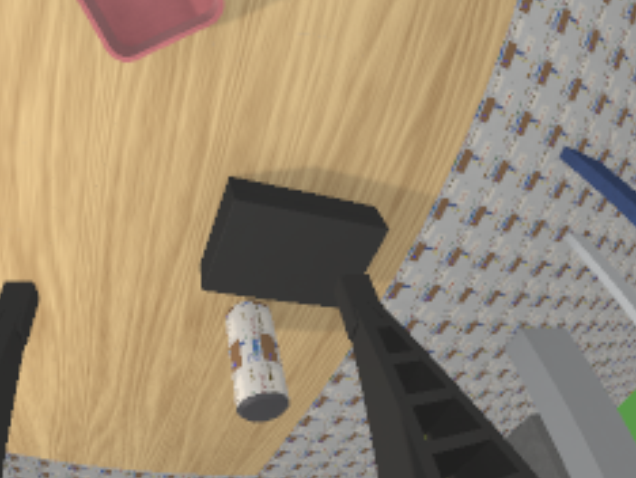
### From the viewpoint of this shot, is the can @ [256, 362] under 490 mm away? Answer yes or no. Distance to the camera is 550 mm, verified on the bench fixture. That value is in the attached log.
no

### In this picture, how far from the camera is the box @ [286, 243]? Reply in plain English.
The depth is 525 mm.

